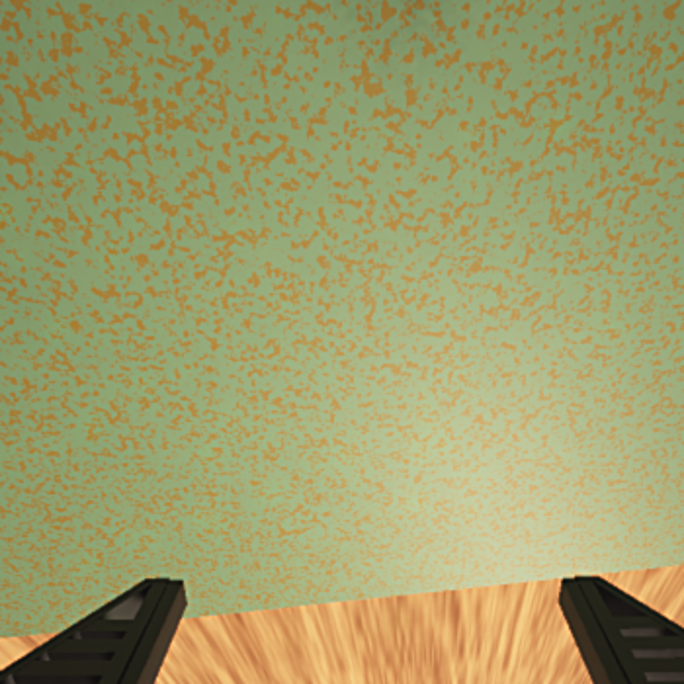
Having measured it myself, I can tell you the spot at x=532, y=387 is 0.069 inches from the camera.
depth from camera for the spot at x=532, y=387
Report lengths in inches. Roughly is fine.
I think there's been a mix-up: it looks like 5 inches, not 0.069 inches.

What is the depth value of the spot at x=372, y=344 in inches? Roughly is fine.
About 5 inches

